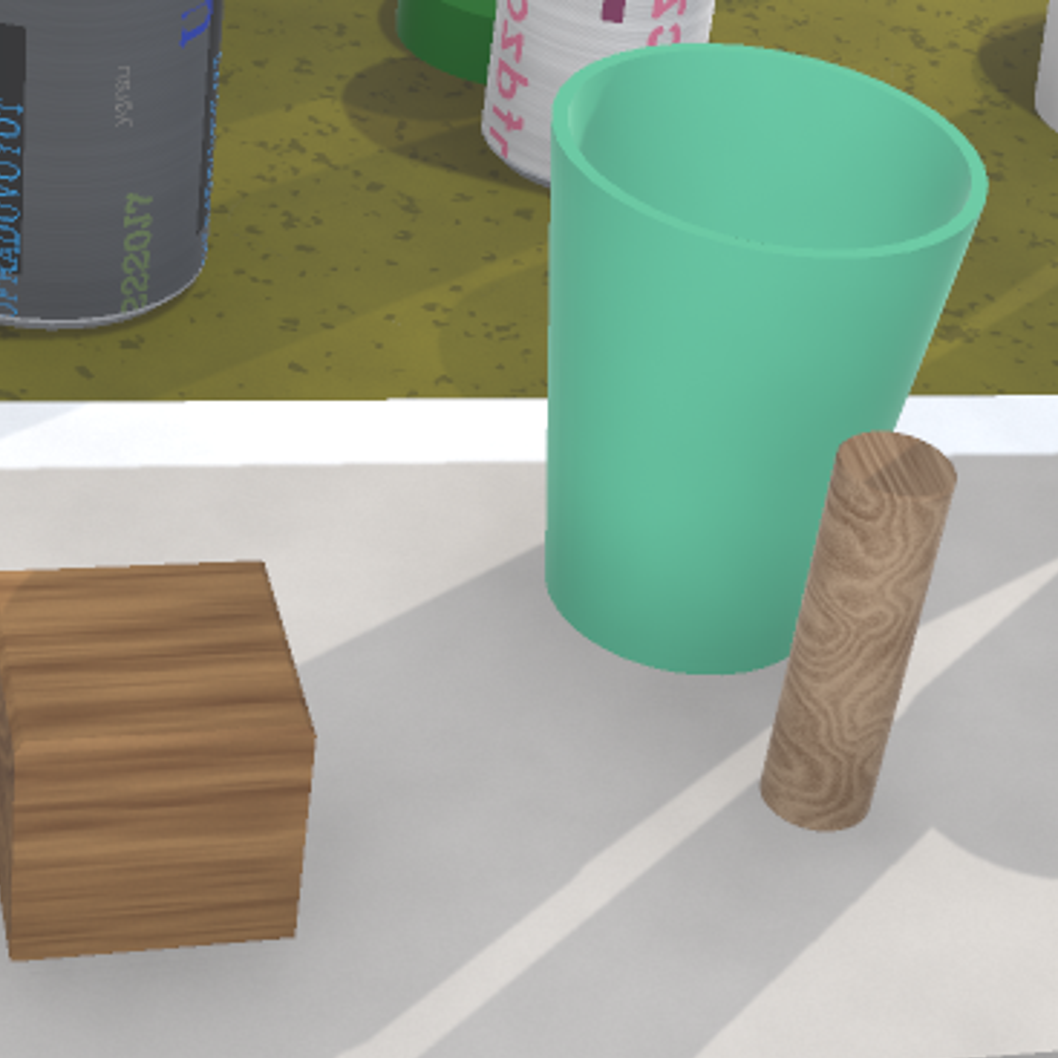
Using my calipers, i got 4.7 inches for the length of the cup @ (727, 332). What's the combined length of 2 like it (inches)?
9.4

